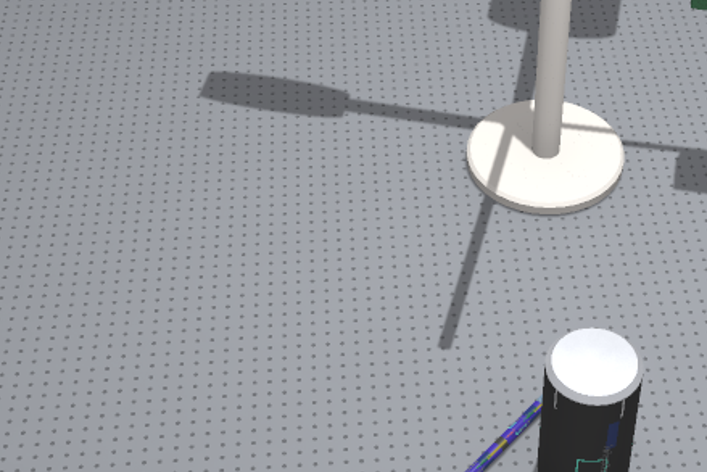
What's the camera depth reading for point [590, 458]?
About 104.4 cm
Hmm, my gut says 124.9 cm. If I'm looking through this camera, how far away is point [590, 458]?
About 104.4 cm
